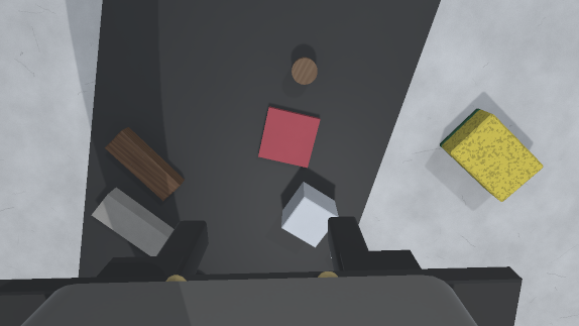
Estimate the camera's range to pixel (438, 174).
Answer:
Approx. 419 millimetres.
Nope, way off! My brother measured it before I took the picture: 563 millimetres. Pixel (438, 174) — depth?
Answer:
563 millimetres.
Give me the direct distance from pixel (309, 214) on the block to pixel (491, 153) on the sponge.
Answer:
Approx. 265 millimetres.
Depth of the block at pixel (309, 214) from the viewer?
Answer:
Approx. 519 millimetres.
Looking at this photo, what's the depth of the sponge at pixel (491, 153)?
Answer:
Approx. 504 millimetres.
